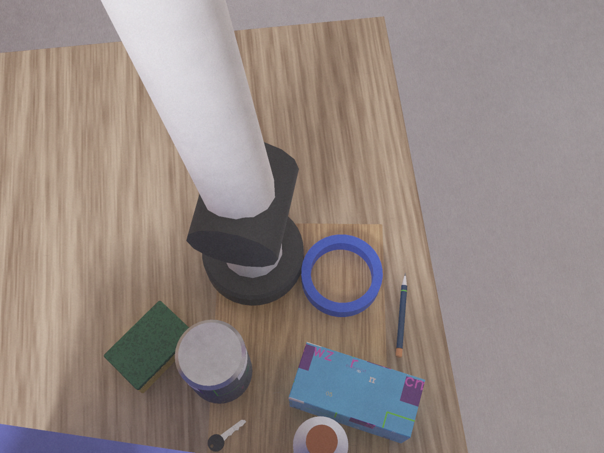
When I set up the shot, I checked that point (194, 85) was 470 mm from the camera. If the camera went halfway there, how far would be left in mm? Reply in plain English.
That comes to 235 mm.

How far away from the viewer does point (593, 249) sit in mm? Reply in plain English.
The camera sees point (593, 249) at a depth of 1711 mm.

